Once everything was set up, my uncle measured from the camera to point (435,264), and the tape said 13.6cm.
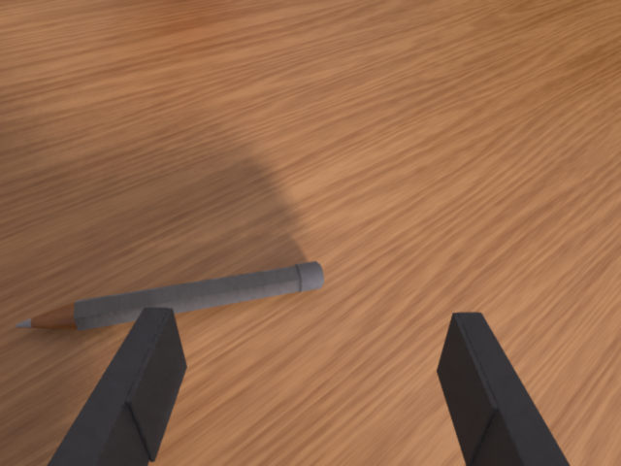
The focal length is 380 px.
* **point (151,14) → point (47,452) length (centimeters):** 17.8
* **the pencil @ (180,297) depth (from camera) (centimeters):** 10.5
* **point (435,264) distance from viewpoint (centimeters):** 13.6
